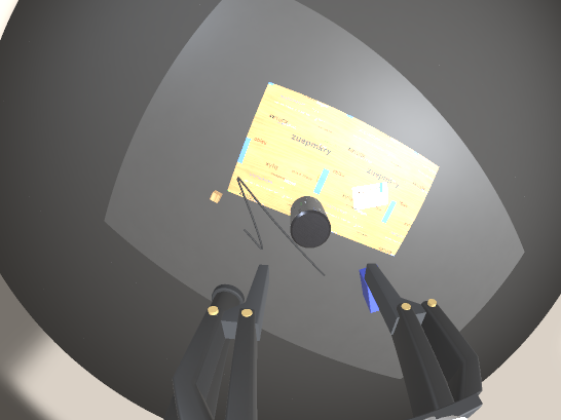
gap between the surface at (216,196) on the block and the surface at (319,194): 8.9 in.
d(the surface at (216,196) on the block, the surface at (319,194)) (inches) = 8.9
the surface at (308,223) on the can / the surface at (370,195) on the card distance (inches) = 7.4
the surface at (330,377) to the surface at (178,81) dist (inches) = 87.3
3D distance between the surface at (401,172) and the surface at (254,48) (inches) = 16.9
